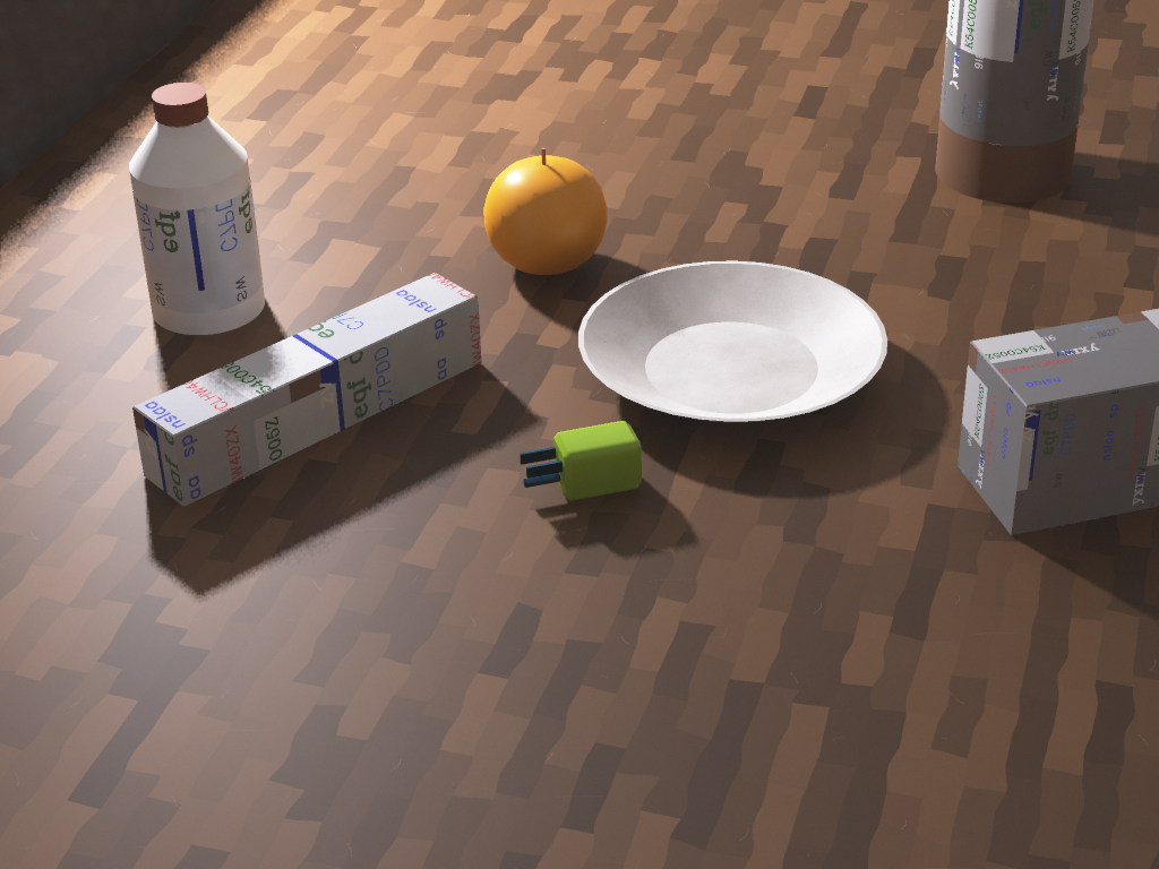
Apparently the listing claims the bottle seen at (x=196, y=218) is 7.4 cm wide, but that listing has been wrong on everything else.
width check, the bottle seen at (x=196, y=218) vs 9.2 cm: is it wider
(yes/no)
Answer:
no
